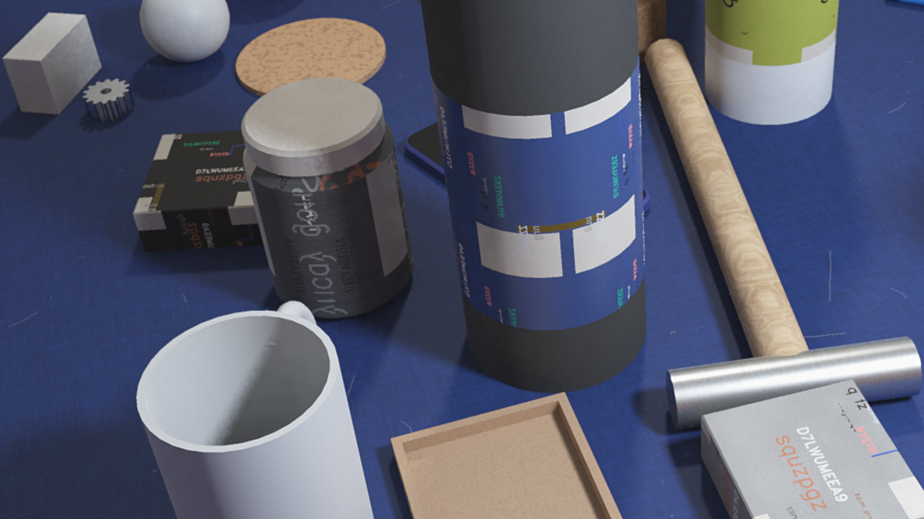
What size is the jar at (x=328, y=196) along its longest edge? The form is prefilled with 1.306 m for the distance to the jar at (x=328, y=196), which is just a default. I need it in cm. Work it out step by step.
Distance ≈ 66.9 cm
Opposite edges: (301, 81), (359, 314)
Span in the image = √((359 − 301)² + (314 − 81)²) = 240 px
Focal length ≈ 1350 px
True span = distance × span in the image / focal length = 66.9 × 240 / 1350 = 11.9 cm
